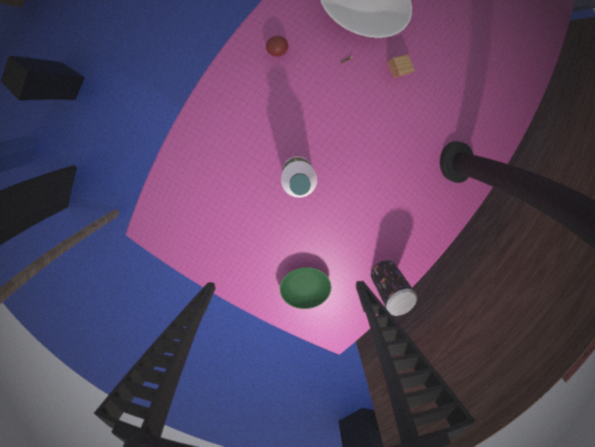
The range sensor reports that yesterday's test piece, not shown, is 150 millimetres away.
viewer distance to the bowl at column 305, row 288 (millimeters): 550
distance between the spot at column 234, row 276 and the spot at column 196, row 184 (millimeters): 217
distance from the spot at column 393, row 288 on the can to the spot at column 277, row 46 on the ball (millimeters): 481
